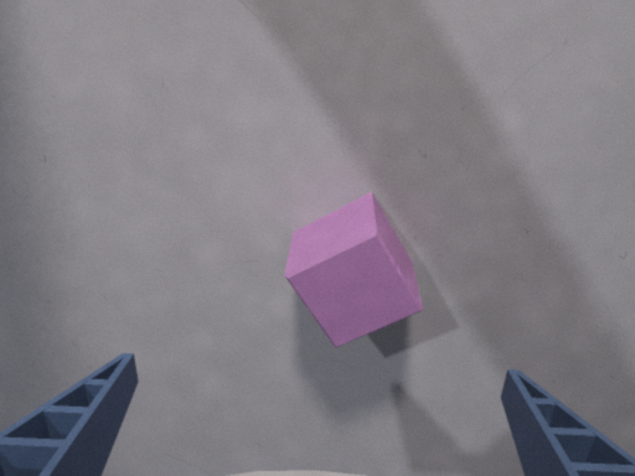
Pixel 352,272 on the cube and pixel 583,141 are 0.112 metres apart.
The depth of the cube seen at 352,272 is 0.202 metres.
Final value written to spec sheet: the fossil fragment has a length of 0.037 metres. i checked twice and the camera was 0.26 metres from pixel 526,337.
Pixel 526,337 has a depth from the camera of 0.26 metres.
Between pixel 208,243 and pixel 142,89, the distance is 0.074 metres.
